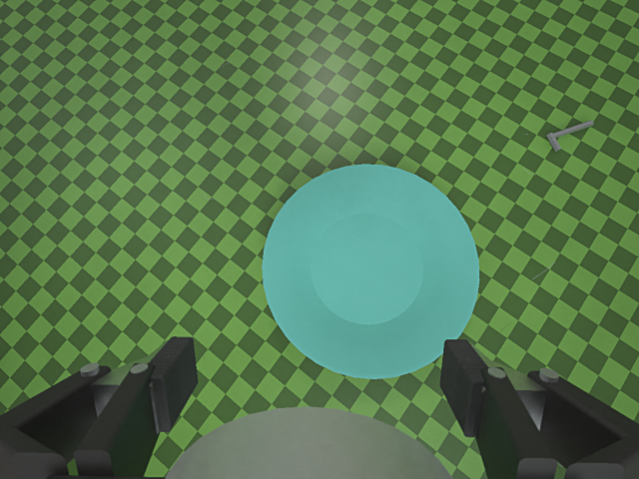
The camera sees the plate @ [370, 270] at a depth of 23 centimeters.
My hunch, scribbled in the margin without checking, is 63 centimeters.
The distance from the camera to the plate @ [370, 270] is 23 centimeters.
